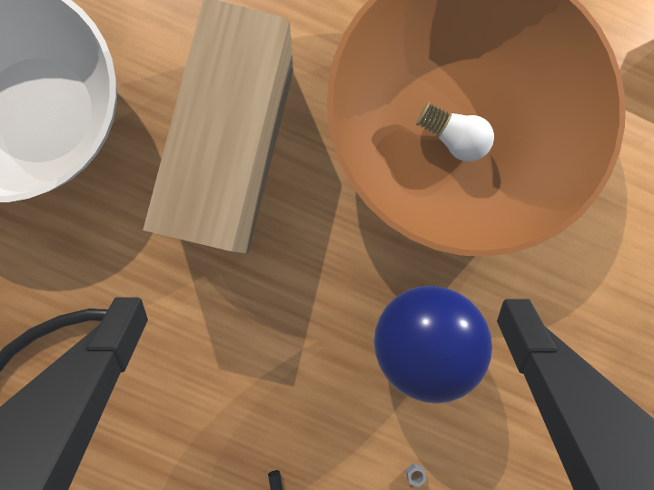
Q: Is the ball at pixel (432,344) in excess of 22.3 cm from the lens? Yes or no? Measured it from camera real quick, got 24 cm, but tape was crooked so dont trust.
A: no
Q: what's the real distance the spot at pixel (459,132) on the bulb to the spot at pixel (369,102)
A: roughly 5.1 cm
